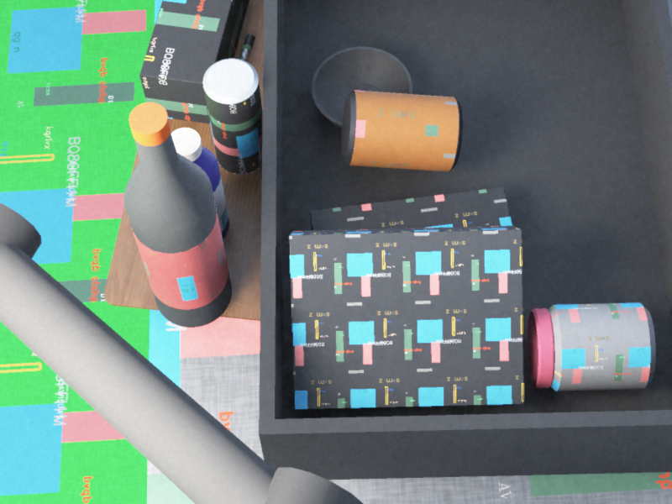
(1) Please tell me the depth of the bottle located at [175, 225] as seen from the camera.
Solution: approximately 1.089 m
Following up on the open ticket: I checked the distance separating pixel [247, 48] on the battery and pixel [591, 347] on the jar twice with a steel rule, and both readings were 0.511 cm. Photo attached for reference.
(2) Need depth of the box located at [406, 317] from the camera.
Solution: approximately 1.152 m
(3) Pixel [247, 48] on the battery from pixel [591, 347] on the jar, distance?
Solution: About 0.511 m, going by the photo. Is 0.511 cm a typo?
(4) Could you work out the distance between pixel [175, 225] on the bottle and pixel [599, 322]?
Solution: approximately 0.386 m
